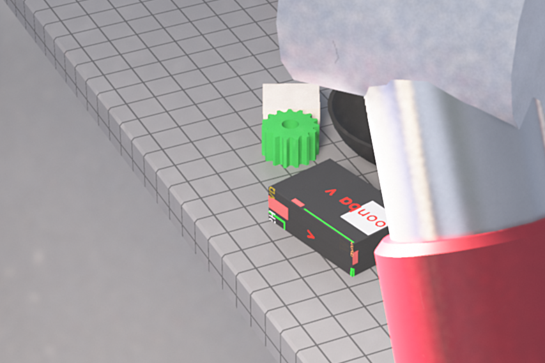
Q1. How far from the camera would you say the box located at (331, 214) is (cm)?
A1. ~145.3 cm.

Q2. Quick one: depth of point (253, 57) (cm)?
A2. ~167.3 cm.

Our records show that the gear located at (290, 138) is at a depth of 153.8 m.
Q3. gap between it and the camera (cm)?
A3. Roughly 153.8 cm. The 153.8 m figure must have the wrong number or unit.

